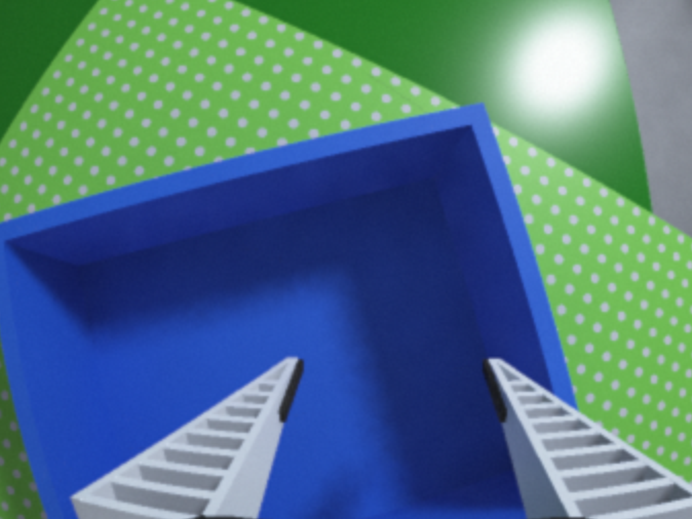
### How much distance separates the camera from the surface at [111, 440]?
21.6 cm.

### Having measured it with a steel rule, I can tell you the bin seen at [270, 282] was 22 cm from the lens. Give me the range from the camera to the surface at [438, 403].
21.6 cm.

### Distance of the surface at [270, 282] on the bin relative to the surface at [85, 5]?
19.1 cm.

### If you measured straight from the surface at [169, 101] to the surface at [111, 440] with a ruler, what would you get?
15.9 cm.

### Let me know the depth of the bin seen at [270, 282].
22 cm.

